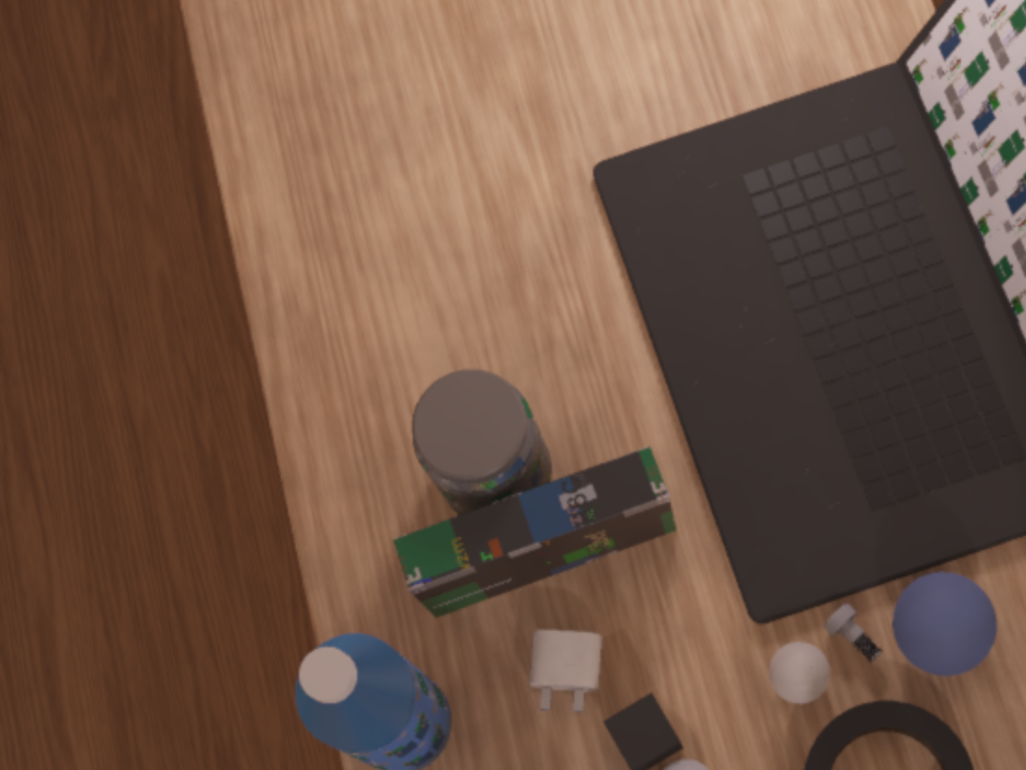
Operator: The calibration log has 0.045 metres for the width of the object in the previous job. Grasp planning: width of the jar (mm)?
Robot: Approx. 78 millimeters.
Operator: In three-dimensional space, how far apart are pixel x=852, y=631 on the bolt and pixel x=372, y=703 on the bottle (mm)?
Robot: Approx. 332 millimeters.
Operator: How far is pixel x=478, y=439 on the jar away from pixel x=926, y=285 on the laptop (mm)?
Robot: Approx. 345 millimeters.
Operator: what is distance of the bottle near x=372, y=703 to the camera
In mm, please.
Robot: Approx. 1032 millimeters.
